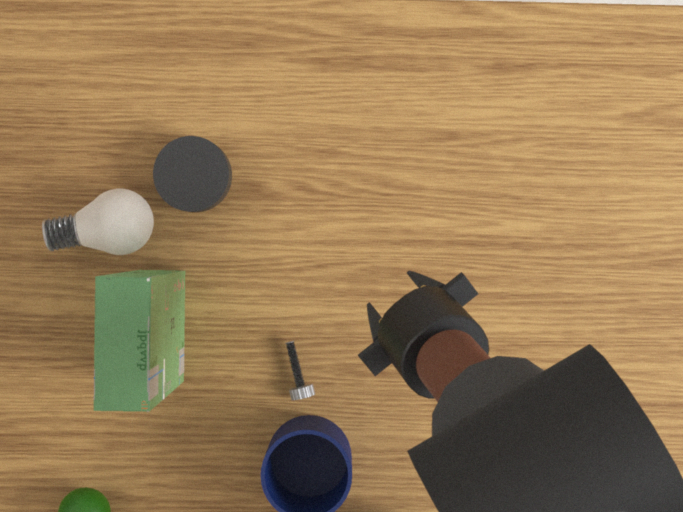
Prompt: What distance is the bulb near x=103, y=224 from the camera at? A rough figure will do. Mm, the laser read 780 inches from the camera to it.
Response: About 36 inches, going by the photo. Is 780 inches a typo?

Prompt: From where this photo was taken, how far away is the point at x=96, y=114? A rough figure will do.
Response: 38 inches

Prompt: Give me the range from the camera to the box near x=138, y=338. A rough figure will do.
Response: 31 inches

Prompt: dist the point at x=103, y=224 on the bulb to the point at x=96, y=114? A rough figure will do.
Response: 4 inches

